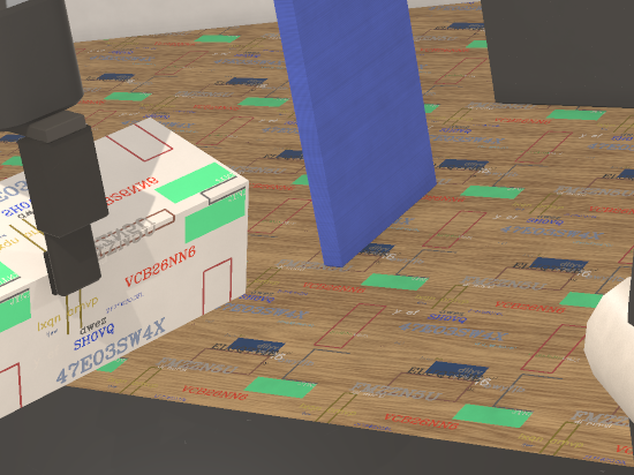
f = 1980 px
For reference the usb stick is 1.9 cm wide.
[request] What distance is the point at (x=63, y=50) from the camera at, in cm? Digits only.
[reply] 83
